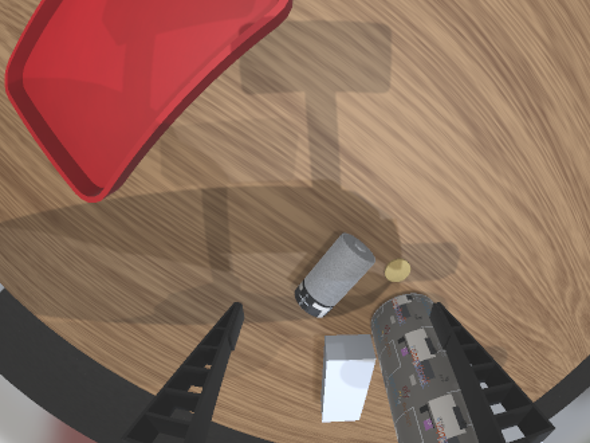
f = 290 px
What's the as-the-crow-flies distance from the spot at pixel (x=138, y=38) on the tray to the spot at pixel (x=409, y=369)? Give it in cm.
24.3cm
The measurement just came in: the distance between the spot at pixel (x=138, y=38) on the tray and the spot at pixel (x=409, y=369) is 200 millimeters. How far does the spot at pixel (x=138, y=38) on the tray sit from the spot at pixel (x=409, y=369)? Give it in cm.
20cm
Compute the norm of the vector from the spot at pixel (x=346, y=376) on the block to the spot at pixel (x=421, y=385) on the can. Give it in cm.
7.1cm
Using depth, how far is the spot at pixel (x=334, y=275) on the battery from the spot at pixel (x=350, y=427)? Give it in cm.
20.8cm
